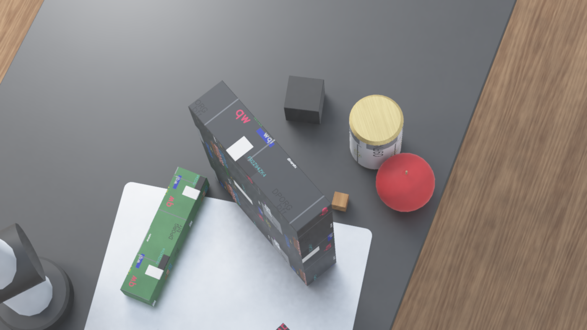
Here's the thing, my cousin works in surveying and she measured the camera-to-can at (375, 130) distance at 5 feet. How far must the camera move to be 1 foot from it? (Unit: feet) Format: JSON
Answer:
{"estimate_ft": 4}
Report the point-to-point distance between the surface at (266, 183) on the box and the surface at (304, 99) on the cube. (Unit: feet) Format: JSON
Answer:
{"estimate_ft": 1}
